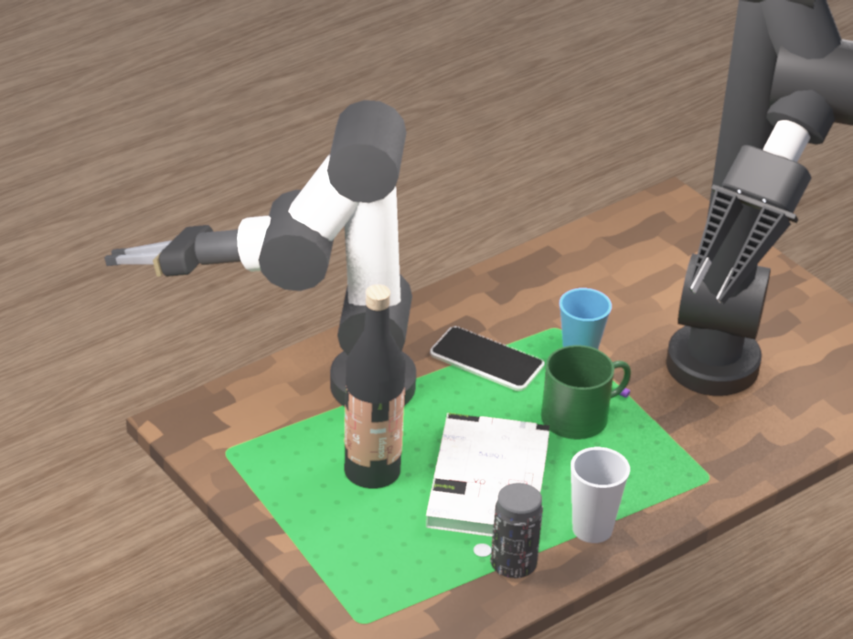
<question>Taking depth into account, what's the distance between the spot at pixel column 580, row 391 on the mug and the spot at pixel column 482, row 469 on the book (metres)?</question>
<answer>0.17 m.</answer>
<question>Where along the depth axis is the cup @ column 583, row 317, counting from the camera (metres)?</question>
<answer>3.11 m.</answer>
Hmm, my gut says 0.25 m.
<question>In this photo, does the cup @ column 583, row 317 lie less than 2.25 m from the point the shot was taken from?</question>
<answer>Nope.</answer>
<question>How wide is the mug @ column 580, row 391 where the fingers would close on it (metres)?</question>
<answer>0.1 m.</answer>
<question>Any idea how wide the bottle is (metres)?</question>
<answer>0.08 m.</answer>
